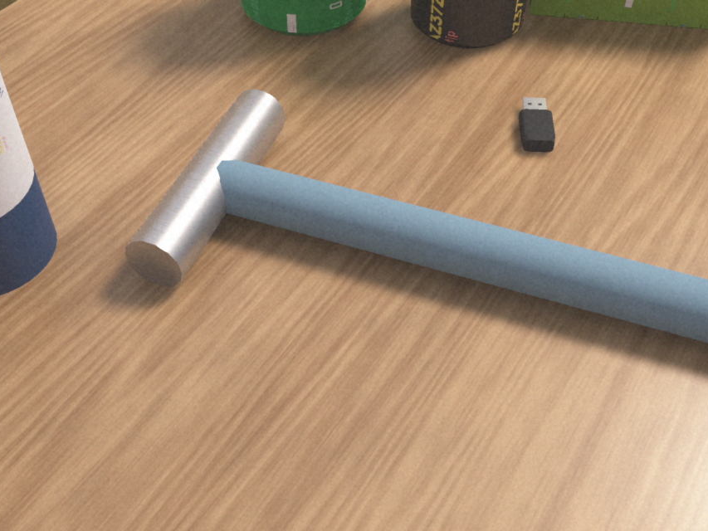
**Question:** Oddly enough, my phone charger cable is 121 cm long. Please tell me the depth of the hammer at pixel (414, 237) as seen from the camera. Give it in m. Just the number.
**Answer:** 0.373

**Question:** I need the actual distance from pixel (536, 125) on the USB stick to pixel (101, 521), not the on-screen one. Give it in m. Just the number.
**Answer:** 0.275

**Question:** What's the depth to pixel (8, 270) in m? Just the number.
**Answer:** 0.373

